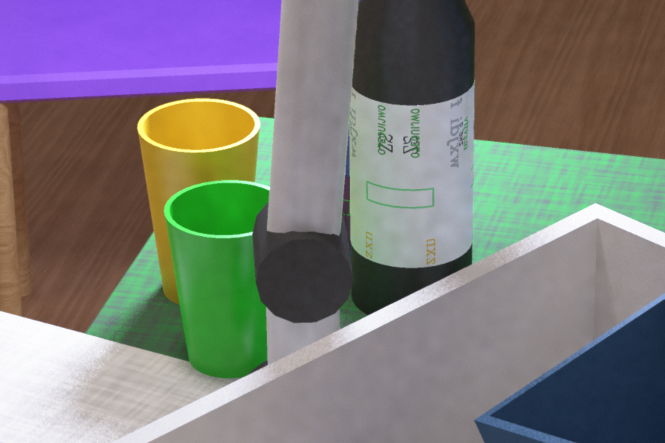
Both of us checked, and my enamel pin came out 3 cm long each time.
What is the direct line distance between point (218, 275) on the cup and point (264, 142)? 34 cm
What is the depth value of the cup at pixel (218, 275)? 173 cm
